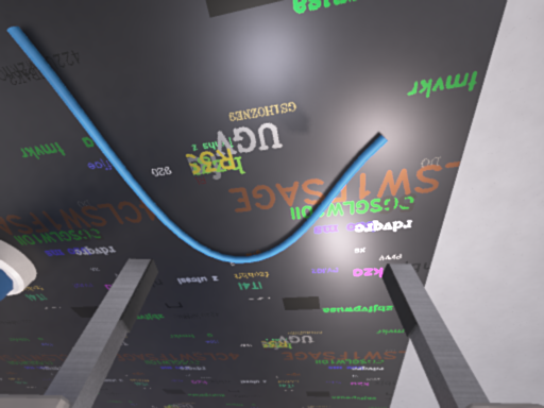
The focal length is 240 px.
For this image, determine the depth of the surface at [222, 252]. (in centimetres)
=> 25.6
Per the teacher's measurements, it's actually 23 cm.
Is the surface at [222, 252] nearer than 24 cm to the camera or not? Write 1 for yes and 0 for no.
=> 1
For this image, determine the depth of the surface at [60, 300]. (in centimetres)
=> 29.9
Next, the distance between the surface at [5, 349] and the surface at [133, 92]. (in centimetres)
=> 52.7
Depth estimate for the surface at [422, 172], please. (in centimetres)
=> 16.9
